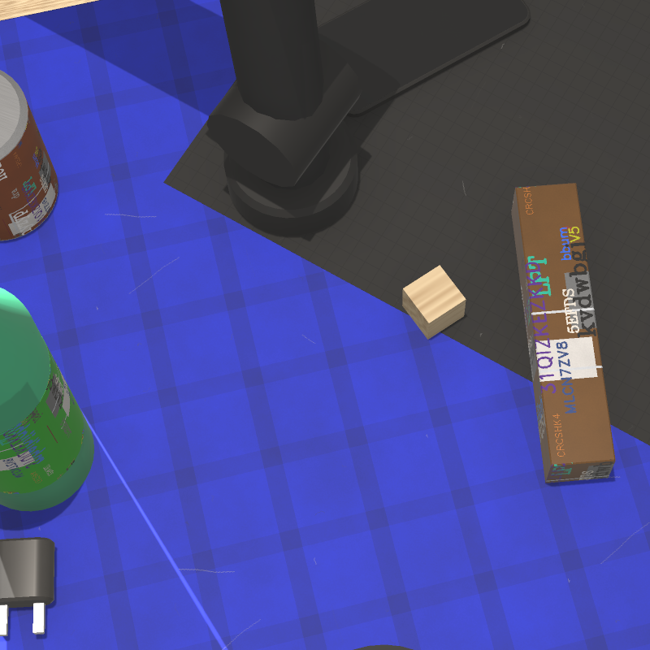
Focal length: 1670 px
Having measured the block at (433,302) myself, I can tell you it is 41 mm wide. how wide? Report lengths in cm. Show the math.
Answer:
Physical span ≈ 4.1 cm, as given
Answer: 4.1 cm
